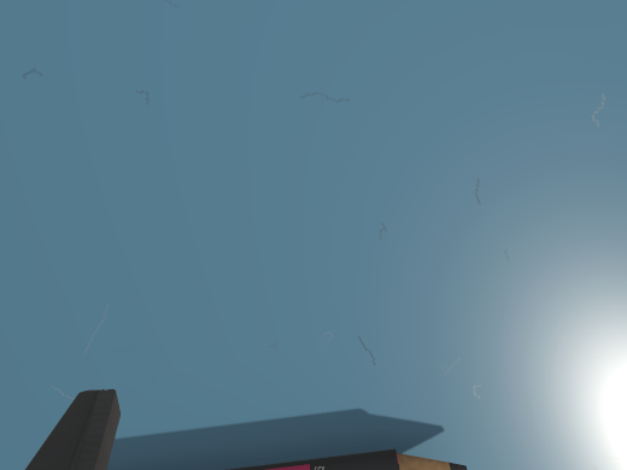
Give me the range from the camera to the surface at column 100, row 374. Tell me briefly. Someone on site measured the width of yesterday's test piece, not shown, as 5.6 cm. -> 21 cm, roughly.
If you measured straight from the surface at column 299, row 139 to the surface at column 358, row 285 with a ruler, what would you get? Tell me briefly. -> I'd say 5 cm.
